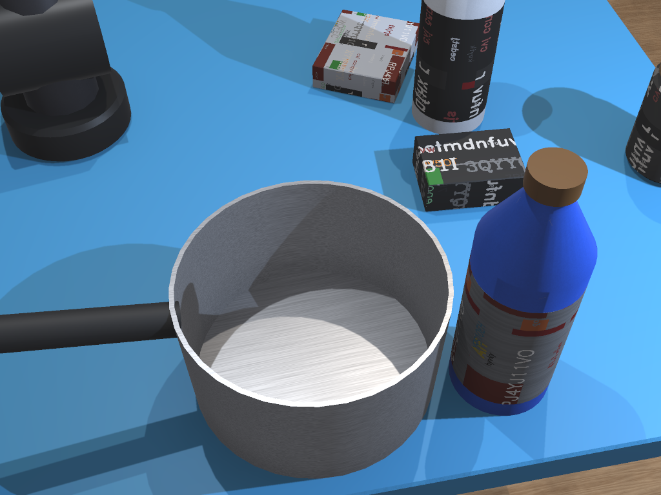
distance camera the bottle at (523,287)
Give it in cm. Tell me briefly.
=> Roughly 43.5 centimetres from the viewpoint.
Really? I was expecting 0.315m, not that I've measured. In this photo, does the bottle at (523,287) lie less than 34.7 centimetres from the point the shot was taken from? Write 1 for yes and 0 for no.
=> 0
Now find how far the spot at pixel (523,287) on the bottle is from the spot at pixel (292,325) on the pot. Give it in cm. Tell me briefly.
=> Close to 19.7 centimetres.
